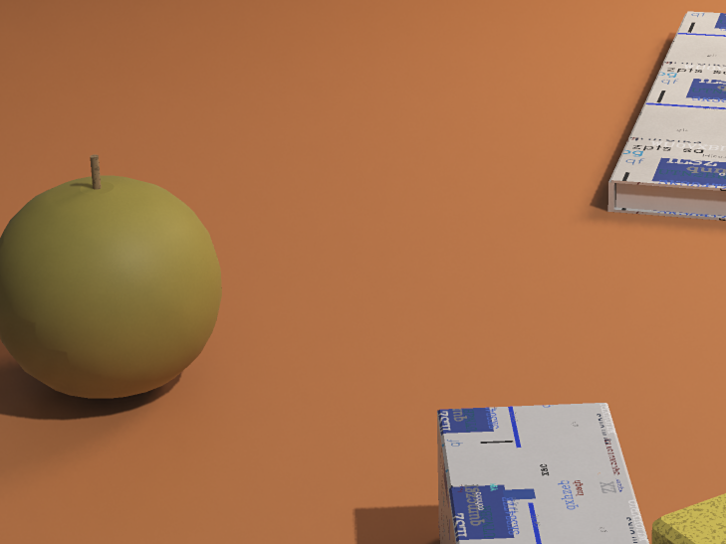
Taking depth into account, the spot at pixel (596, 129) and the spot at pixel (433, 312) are 18 centimetres apart.
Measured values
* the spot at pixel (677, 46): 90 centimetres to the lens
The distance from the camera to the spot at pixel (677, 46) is 90 centimetres.
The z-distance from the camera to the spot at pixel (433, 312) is 70 centimetres.
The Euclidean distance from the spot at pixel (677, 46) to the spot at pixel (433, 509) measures 37 centimetres.
